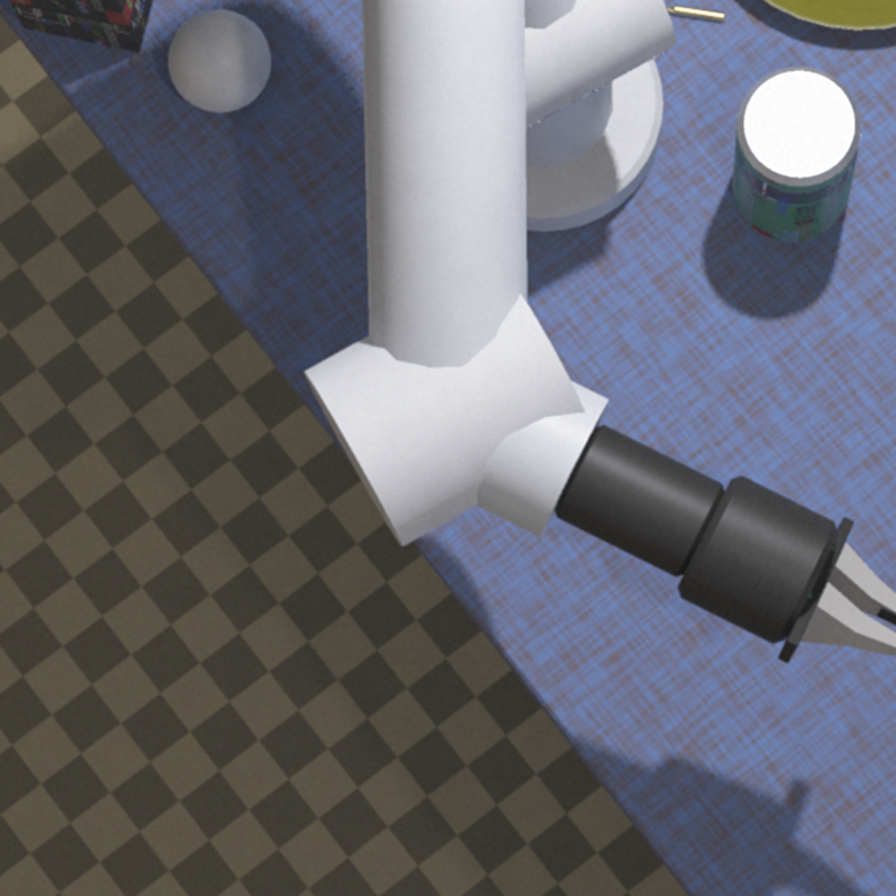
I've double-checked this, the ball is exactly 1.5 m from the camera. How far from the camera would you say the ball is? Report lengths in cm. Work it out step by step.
Distance ≈ 150.0 cm (as stated)
So the depth is 150.0 cm.
